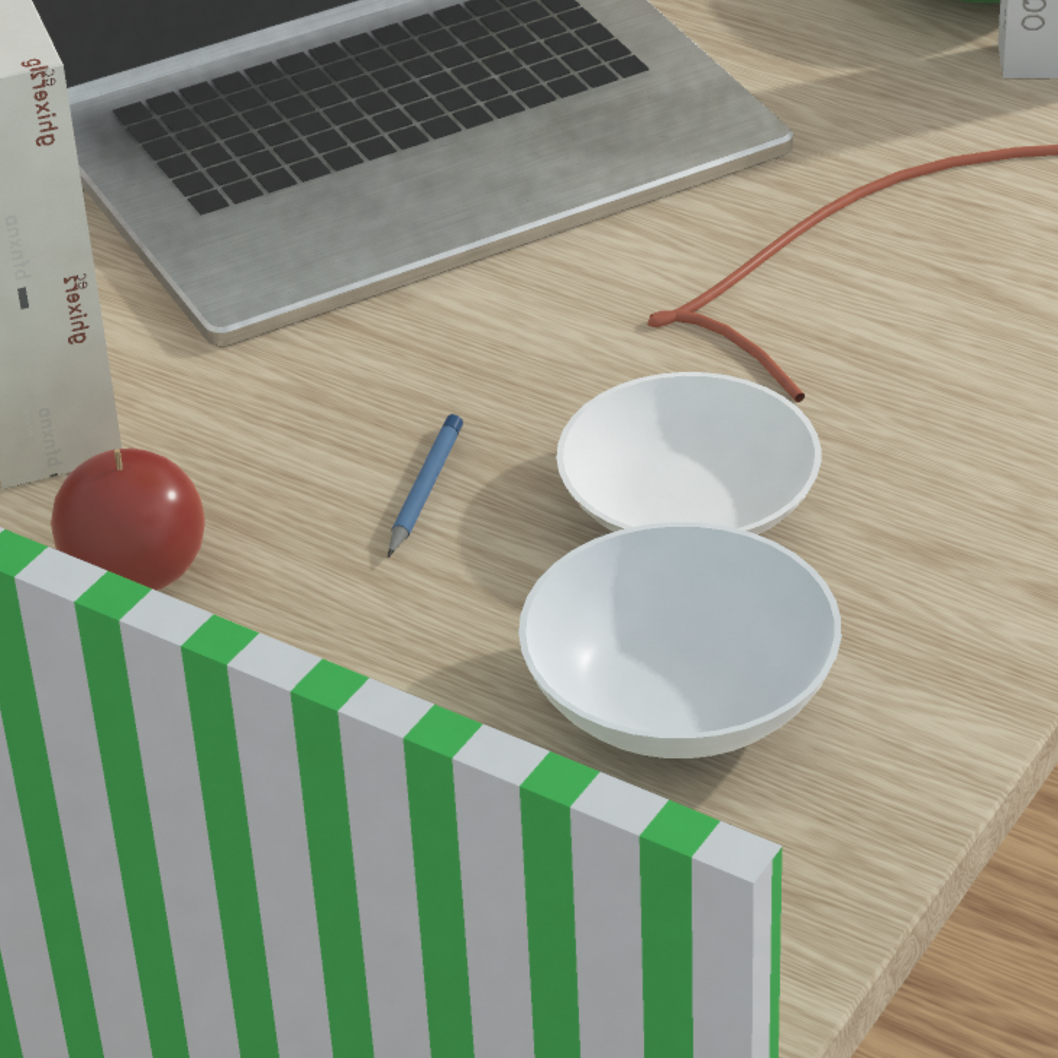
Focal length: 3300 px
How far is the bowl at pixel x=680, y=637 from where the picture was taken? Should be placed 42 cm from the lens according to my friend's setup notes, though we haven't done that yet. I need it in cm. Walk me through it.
Physical size ≈ 13.6 cm
Opposite edges: (520, 640), (840, 640)
Size in pixels = 840 − 520 = 320 px
Distance from the camera = focal length × physical size ÷ size in pixels = 3300 × 13.6 ÷ 320 = 140.2 cm
